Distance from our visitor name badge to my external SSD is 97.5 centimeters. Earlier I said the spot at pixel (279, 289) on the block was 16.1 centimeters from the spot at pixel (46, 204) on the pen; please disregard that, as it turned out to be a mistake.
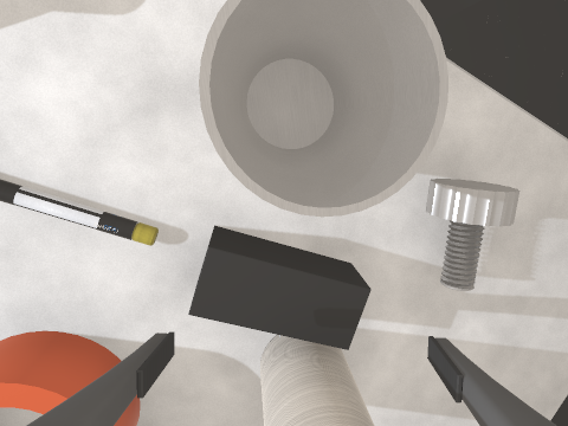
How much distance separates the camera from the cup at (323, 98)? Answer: About 22.7 centimeters from the camera.
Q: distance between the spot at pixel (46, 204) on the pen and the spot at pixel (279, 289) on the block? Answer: That's roughly 12.7 centimeters.
